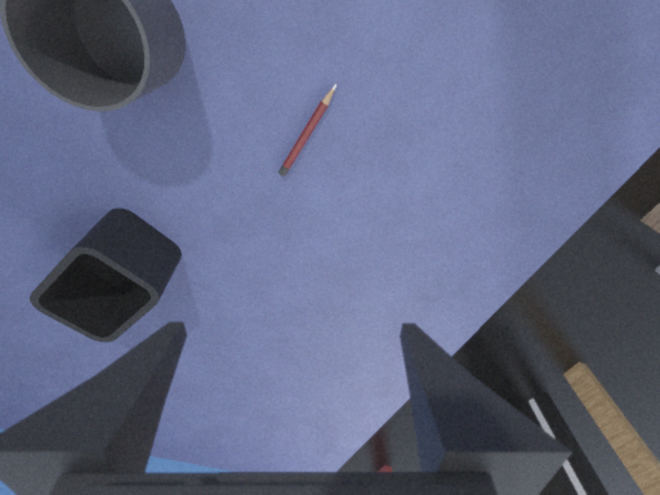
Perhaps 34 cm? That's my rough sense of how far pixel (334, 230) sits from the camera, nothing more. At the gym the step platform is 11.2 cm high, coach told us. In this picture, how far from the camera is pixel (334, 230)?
Roughly 39.1 cm
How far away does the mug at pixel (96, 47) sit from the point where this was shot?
Roughly 28.4 cm
